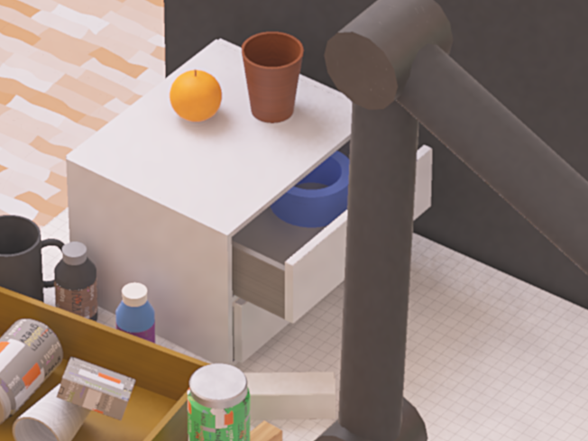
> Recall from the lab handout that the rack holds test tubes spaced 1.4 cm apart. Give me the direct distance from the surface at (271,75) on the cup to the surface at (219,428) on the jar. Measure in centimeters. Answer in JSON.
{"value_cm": 48}
